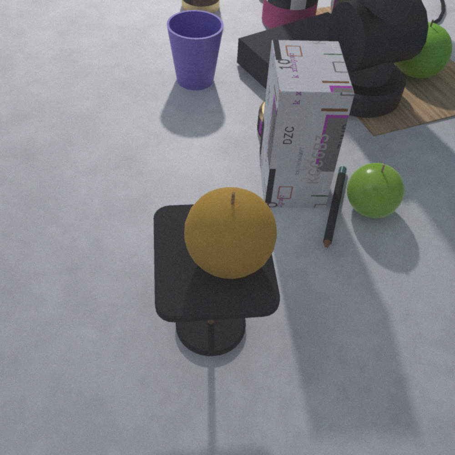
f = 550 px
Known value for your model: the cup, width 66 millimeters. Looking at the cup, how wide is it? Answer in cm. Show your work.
Physical size ~ 6.6 cm (your figure)
There's nothing to calculate: the width is 6.6 cm.
